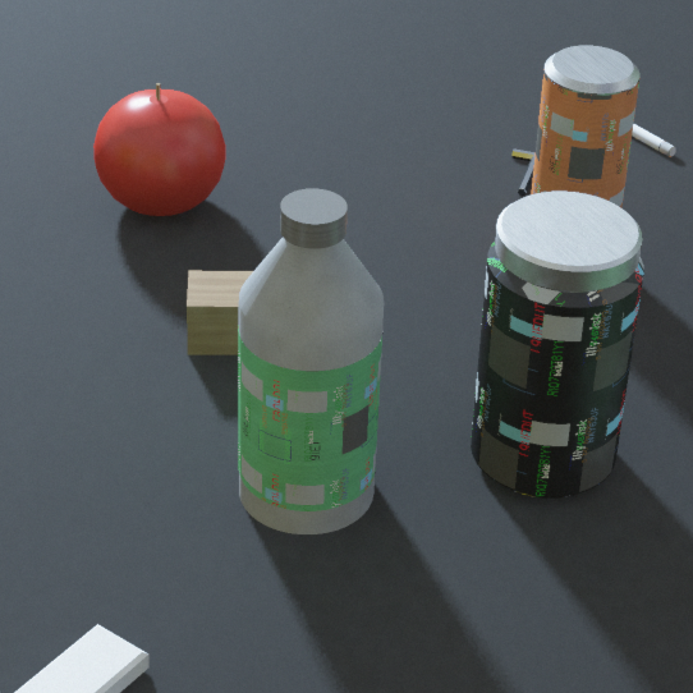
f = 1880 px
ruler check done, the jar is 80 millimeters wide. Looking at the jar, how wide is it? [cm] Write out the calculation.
Physical span: about 8.0 cm (from the question)
There's nothing to calculate: the width is 8.0 cm.
